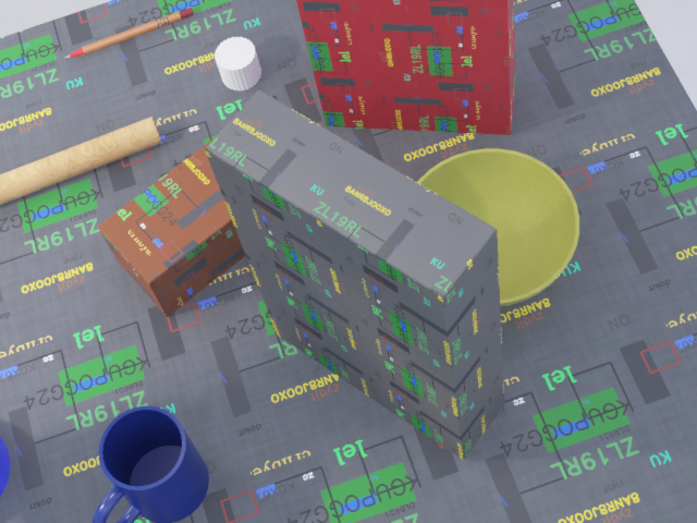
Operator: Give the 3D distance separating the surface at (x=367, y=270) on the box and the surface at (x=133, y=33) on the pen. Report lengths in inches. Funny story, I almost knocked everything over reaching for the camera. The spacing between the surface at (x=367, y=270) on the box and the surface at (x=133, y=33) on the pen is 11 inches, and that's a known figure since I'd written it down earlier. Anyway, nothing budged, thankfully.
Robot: That's given as 11 inches.
